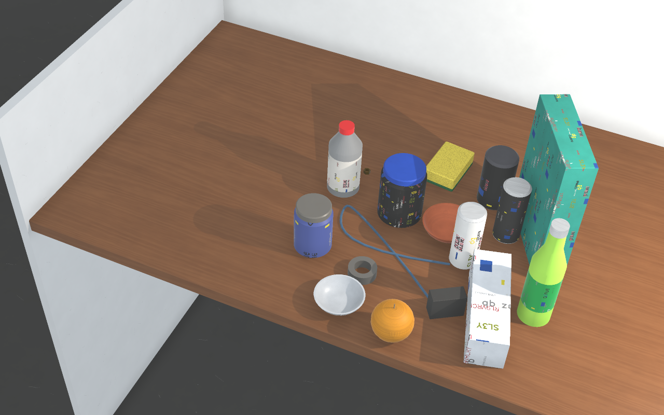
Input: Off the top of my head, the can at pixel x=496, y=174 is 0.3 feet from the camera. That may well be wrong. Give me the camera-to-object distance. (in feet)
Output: Approximately 5.8 feet.
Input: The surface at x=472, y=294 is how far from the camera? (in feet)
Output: 5.2 feet.
